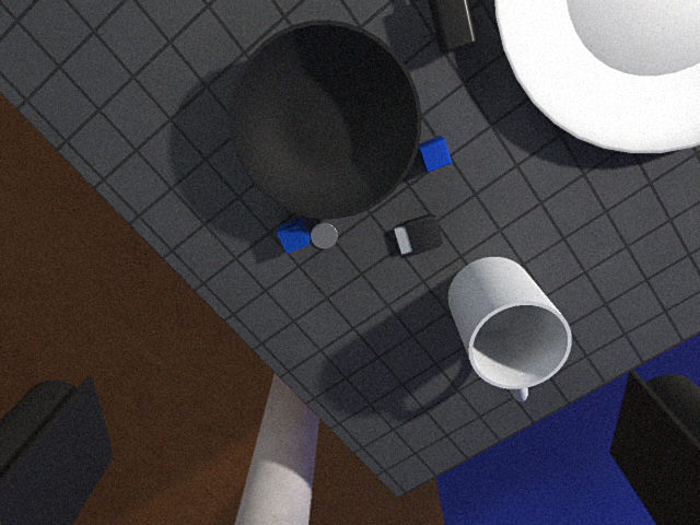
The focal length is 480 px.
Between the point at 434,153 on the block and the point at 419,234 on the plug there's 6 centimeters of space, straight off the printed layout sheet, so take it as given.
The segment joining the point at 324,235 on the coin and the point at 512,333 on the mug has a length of 16 centimeters.
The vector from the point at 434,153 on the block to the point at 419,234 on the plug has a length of 6 centimeters.
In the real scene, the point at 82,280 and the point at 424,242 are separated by 84 centimeters, point to point.
